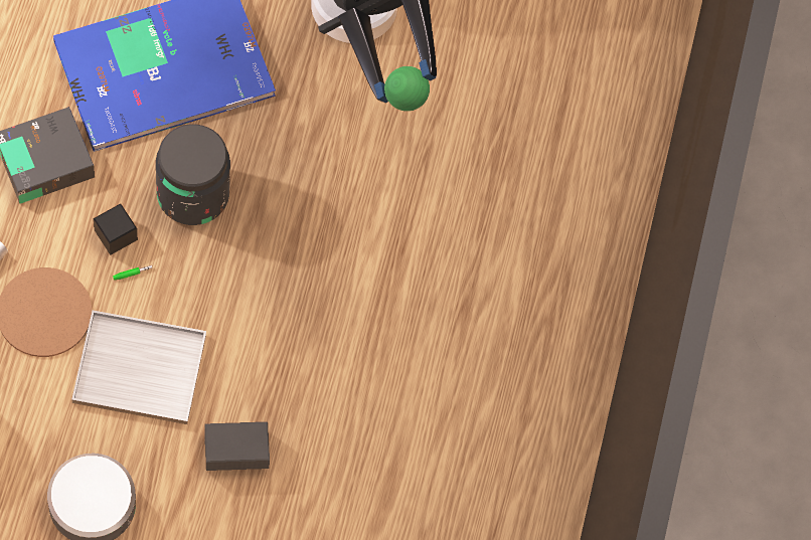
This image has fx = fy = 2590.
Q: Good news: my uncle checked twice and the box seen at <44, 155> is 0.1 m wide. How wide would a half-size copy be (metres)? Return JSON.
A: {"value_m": 0.05}
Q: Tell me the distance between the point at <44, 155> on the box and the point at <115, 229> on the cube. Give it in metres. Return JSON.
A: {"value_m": 0.13}
